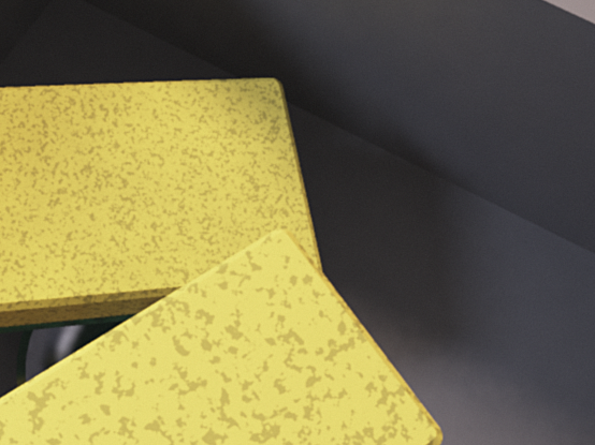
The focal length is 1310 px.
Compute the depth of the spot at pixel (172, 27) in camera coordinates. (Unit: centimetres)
49.8 cm

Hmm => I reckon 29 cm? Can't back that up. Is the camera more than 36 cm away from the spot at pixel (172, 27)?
Yes

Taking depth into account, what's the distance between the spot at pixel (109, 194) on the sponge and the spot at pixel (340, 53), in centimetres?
10 cm

